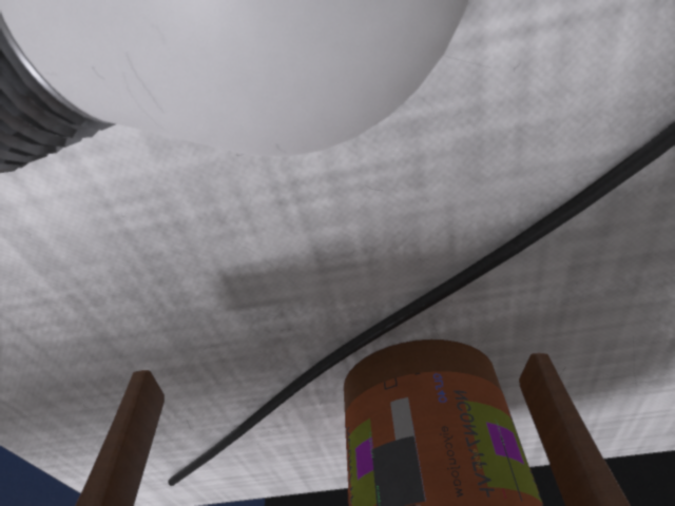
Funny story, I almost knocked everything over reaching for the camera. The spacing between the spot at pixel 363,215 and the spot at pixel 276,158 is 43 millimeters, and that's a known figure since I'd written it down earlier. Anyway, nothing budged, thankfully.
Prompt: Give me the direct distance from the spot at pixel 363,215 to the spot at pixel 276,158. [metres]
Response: 0.043 metres

